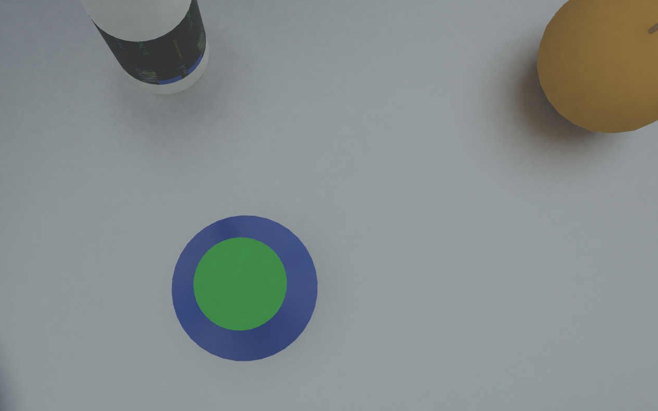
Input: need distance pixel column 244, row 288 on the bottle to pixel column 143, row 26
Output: The distance is about 11.2 cm.
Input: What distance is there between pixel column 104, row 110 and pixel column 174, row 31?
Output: About 8 cm apart.
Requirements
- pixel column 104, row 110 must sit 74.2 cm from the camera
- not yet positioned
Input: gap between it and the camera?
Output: Depth: 34.1 cm.
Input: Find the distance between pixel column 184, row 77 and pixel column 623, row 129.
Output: About 20.6 cm, straight-line.
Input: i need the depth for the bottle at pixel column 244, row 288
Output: 22.5 cm.
